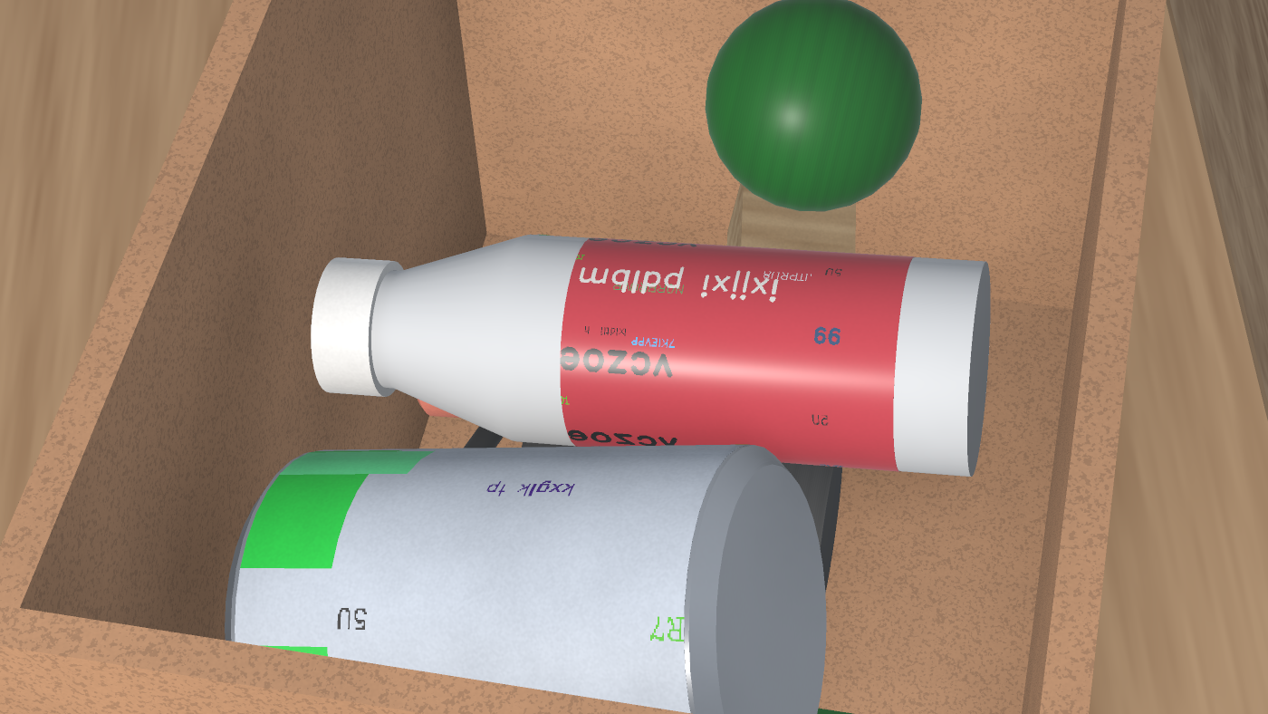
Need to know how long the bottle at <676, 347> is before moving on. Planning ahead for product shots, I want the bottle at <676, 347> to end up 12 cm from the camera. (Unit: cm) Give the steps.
Depth ~ 54.4 cm
Edge pixels: (312, 325), (987, 369)
Apparent size = sqrt((987 - 312)**2 + (369 - 325)**2) = 676 px
Focal length ~ 2560 px
Real size = depth * apparent size / focal length = 54.4 * 676 / 2560 = 14.4 cm
